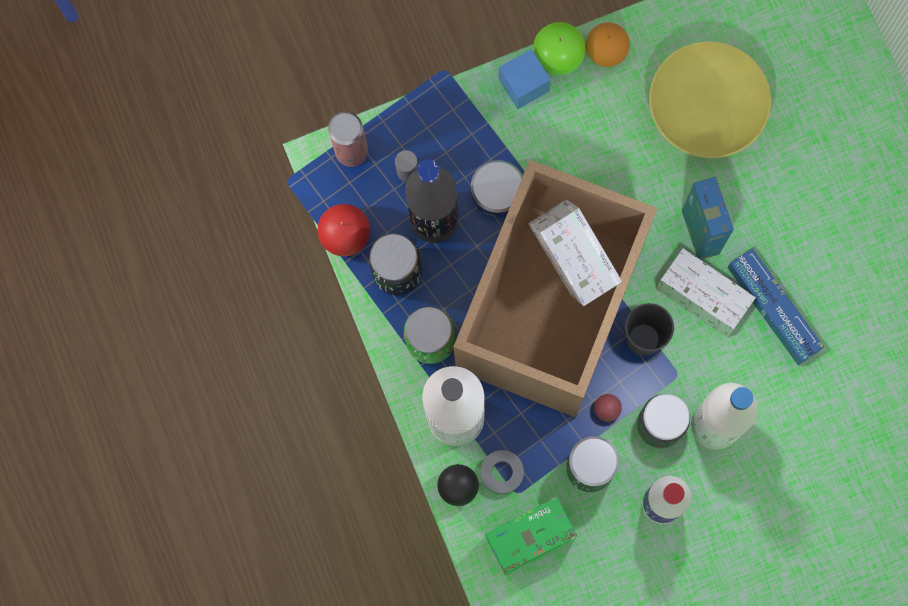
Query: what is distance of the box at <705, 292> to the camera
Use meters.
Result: 2.75 m.
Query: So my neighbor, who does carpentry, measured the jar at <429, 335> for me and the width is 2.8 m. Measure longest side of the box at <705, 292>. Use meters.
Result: 0.13 m.
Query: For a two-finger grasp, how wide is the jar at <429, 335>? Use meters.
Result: I think there's been a mix-up: it looks like 0.08 m, not 2.8 m.
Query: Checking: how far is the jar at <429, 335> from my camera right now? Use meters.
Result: 2.72 m.
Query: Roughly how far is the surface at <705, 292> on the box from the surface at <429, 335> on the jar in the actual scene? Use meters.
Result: 0.43 m.
